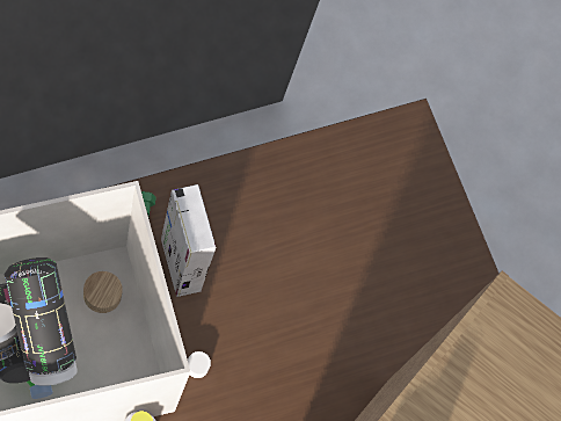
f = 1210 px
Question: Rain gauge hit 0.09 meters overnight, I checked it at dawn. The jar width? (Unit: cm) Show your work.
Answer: Distance ~ 149.8 cm
Edges: (16, 327), (67, 316)
Size in the image = sqrt((67 - 16)**2 + (327 - 316)**2) = 52 px
Real size = distance * size in the image / focal length = 149.8 * 52 / 1210 = 6.4 cm
